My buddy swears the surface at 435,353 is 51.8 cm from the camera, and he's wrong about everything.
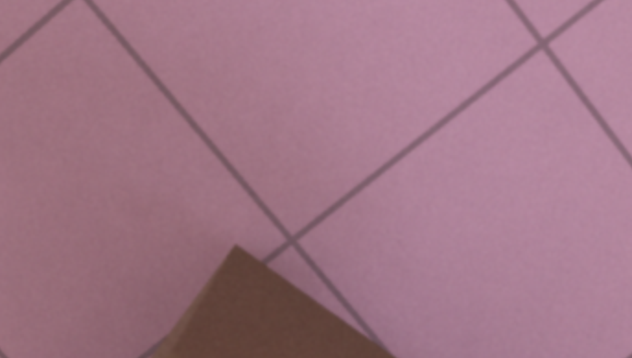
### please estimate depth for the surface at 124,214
About 15.7 cm.

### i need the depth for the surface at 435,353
About 15.7 cm.

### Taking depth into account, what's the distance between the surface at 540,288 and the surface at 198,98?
About 5.8 cm.

